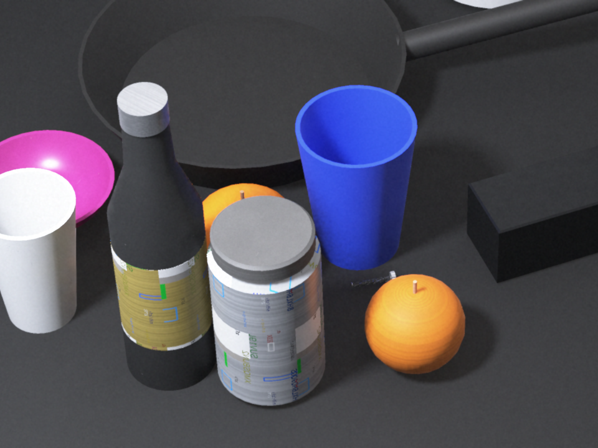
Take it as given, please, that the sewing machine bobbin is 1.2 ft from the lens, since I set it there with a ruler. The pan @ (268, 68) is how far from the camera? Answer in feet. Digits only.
5.5

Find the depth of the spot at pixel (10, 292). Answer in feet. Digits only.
4.9

